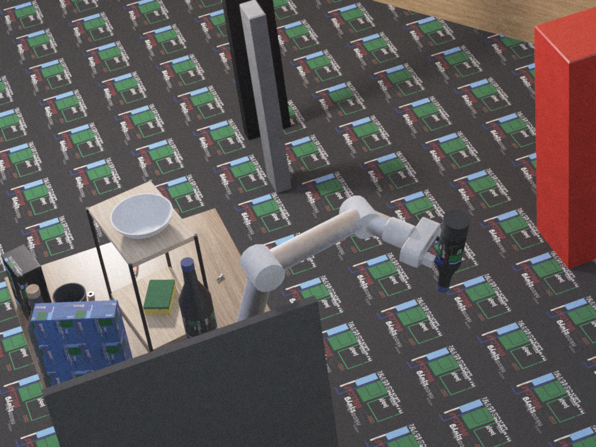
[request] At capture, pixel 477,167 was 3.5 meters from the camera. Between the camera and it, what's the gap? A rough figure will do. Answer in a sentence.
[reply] The depth is 3.5 meters.
